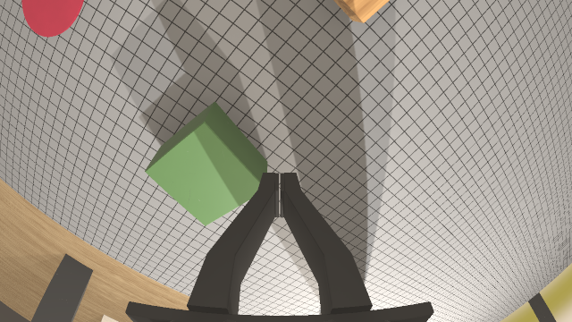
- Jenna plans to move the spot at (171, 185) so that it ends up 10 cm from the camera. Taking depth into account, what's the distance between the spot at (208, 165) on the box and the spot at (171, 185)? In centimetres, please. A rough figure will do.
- about 4 cm
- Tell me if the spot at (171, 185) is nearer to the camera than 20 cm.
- nope
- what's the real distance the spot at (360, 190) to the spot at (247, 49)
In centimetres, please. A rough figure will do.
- about 20 cm
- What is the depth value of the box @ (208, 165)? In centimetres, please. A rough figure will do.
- about 23 cm
